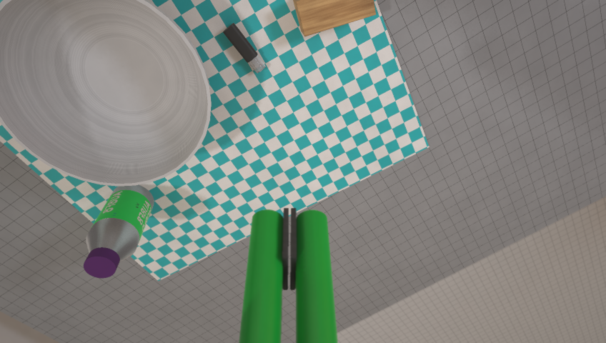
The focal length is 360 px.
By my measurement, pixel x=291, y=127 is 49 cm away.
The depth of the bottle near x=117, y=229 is 42 cm.
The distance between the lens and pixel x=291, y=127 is 49 cm.
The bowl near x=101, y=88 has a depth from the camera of 43 cm.
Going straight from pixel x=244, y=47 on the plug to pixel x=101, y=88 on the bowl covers 18 cm.
